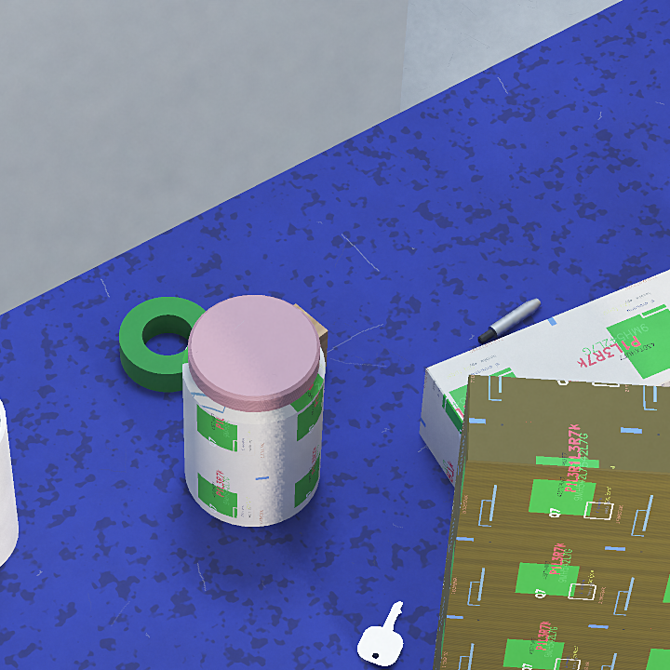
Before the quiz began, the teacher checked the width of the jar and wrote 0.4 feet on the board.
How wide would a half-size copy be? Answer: 0.2 feet
